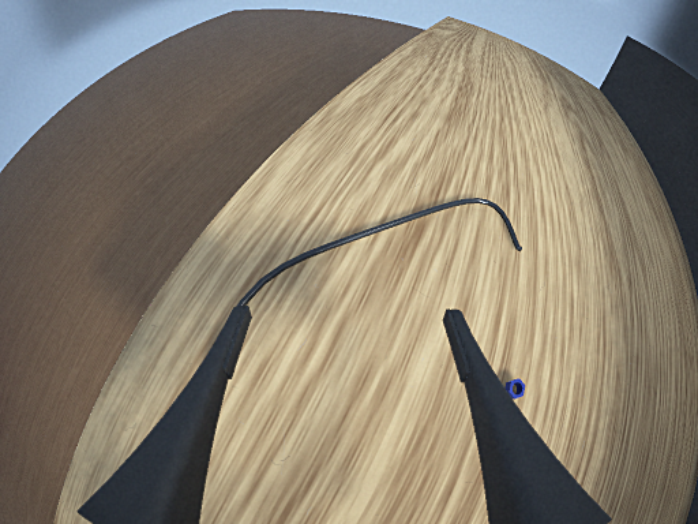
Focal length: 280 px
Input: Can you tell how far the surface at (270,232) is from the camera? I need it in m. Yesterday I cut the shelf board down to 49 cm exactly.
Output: 0.207 m
